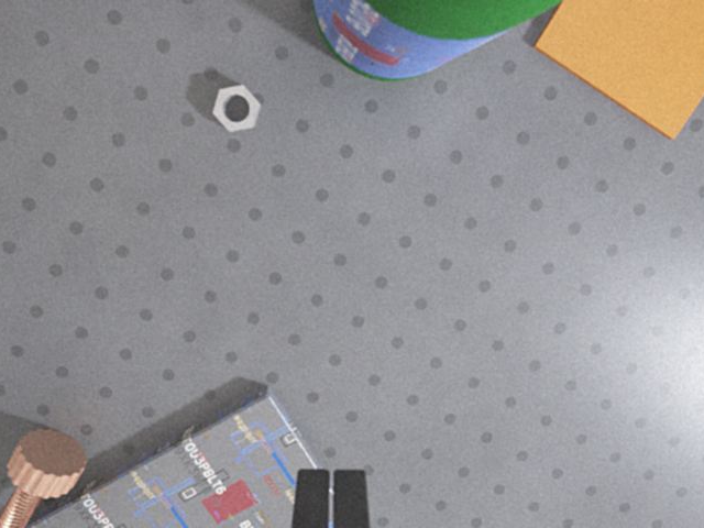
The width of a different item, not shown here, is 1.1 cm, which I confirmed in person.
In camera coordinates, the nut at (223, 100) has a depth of 21.9 cm.
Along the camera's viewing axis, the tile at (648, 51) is 23.2 cm out.
